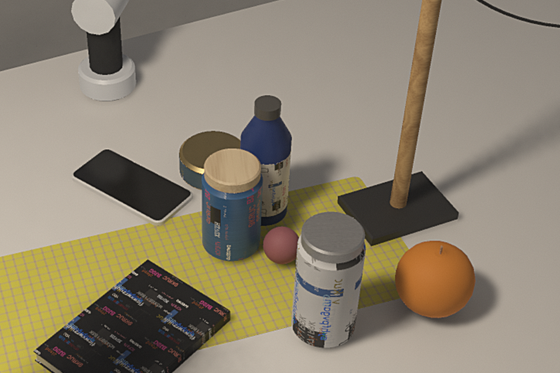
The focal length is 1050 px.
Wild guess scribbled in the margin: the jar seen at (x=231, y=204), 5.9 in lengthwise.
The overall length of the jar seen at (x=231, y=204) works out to 5.1 in.
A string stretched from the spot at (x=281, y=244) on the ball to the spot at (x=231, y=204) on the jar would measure 3.1 in.
